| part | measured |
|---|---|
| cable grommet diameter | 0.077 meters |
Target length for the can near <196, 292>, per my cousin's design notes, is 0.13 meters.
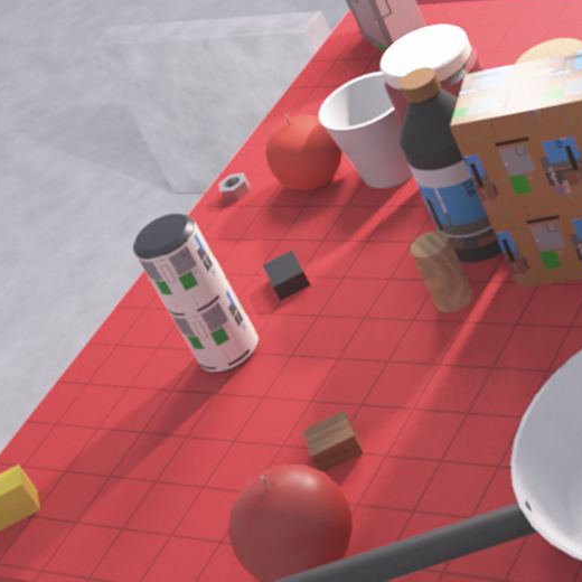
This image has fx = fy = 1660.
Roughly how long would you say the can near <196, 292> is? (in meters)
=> 0.14
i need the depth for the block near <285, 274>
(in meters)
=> 1.42
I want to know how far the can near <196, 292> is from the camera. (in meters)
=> 1.31
